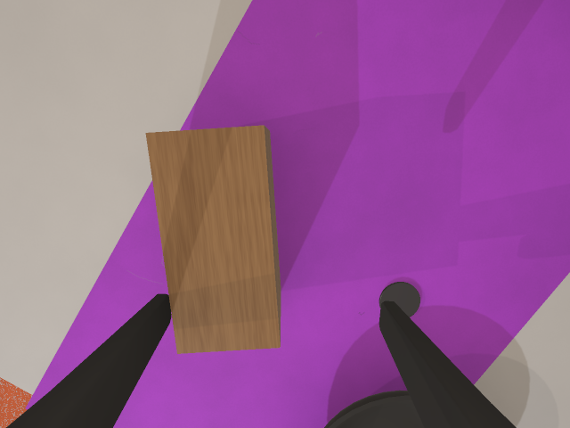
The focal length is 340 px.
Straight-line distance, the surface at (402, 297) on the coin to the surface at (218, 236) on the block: 12 centimetres.
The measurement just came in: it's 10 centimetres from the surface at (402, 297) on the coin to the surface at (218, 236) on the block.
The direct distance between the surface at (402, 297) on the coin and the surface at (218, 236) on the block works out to 10 centimetres.
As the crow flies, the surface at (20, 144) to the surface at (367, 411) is 21 centimetres.
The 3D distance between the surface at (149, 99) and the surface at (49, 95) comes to 4 centimetres.
